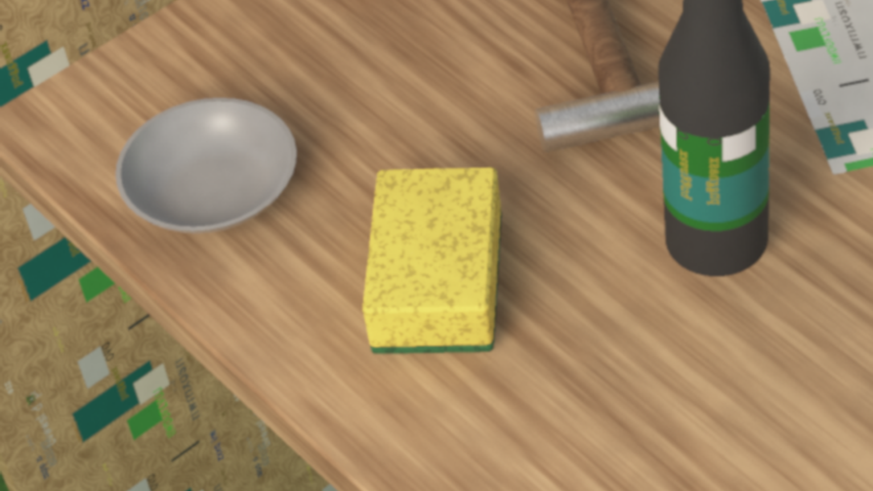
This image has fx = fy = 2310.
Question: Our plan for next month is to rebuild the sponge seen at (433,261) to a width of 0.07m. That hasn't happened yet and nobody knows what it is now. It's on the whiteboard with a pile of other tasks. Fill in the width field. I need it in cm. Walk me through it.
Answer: Distance from the camera ≈ 128.3 cm
Endpoints: (368, 261), (498, 261)
Apparent span = 498 - 368 = 130 px
Physical span = distance from the camera × apparent span / focal length = 128.3 × 130 / 2310 = 7.2 cm
